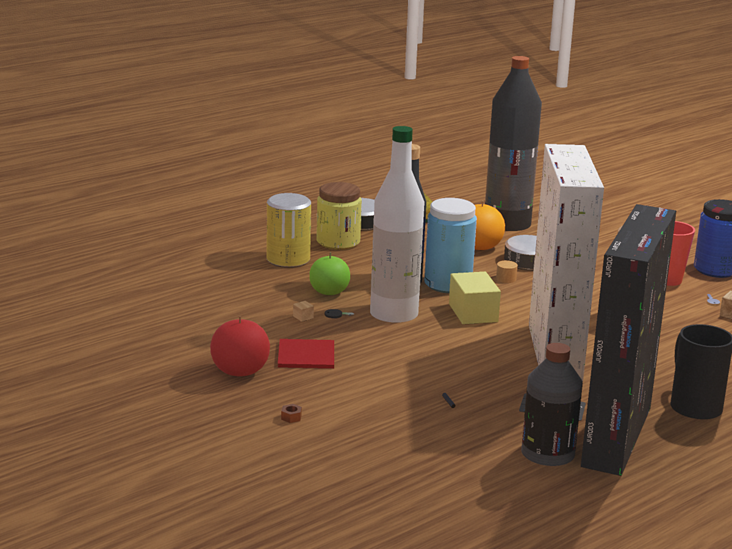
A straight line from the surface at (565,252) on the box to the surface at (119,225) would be 0.92 meters long.
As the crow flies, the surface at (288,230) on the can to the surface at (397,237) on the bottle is 0.27 meters.
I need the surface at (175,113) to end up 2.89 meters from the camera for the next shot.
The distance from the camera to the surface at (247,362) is 1.91 meters.
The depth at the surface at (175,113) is 3.11 meters.
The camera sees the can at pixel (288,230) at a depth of 2.28 meters.
